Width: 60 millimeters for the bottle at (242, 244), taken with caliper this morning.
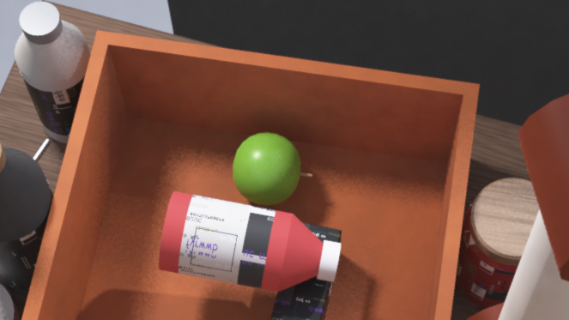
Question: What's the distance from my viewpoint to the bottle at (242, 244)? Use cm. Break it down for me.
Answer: Physical span ≈ 6.0 cm (from the question)
Edges: (243, 285), (257, 207)
Span in the image = √((257 - 243)² + (285 - 207)²) = 79 px
Focal length ≈ 1240 px
Distance from the camera = focal length · physical span / span in the image = 1240 · 6.0 / 79 = 94.2 cm
